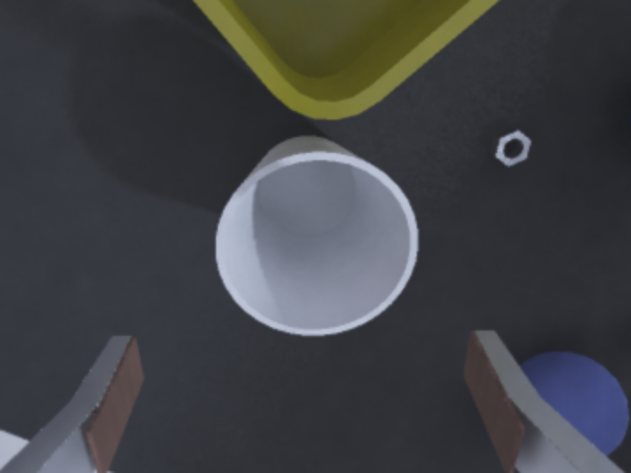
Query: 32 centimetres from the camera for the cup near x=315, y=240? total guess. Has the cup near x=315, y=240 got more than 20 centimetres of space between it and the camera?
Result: yes
